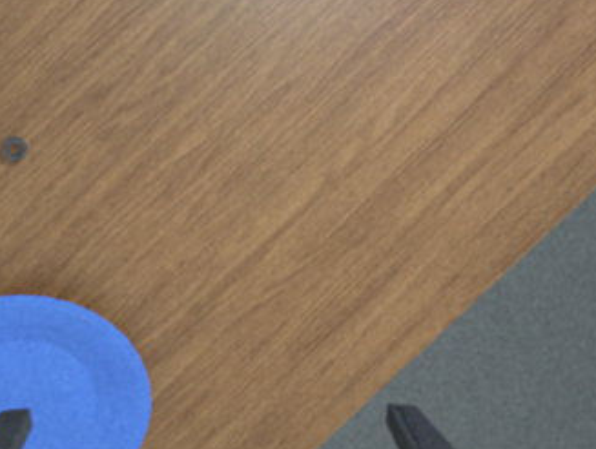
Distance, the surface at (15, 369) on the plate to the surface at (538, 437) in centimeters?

171.5 cm

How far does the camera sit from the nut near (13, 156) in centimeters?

32.3 cm

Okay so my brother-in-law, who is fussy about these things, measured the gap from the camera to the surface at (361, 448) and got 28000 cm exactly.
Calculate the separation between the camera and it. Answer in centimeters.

28000 cm can't be right. It looks like about 143.2 cm.

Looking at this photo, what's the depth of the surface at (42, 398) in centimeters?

36.7 cm

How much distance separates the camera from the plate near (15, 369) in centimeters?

35.4 cm

